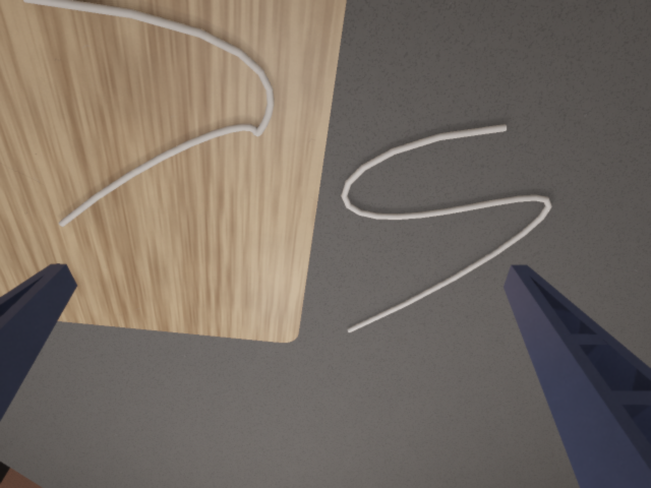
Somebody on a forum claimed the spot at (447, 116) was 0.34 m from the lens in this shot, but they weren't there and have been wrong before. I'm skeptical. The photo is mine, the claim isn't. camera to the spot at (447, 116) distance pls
0.246 m
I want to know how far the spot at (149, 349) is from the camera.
0.381 m
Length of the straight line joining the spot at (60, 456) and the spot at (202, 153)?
0.474 m
